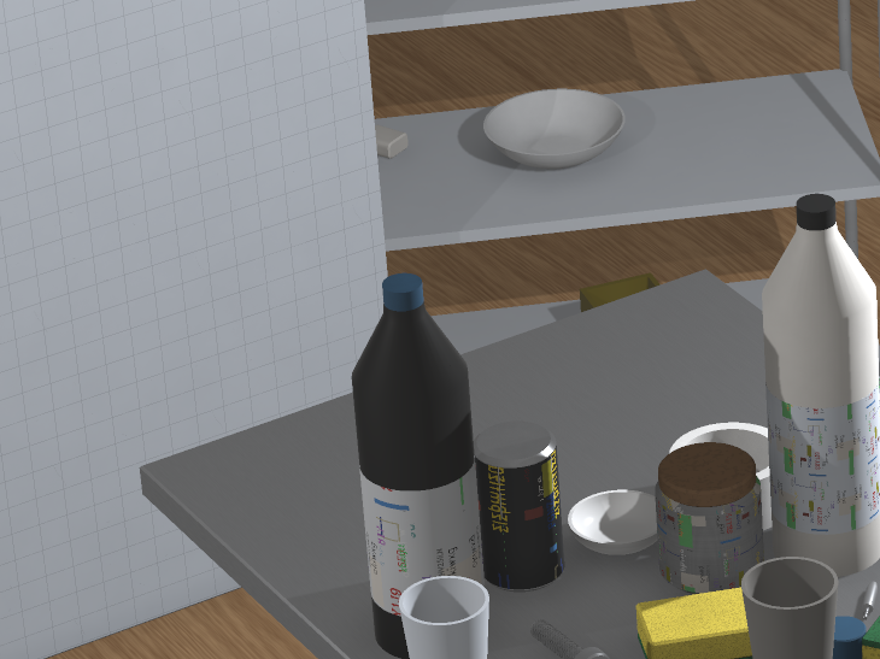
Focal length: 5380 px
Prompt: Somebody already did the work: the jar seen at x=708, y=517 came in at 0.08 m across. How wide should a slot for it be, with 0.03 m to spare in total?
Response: 0.11 m.

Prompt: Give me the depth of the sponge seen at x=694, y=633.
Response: 4.07 m.

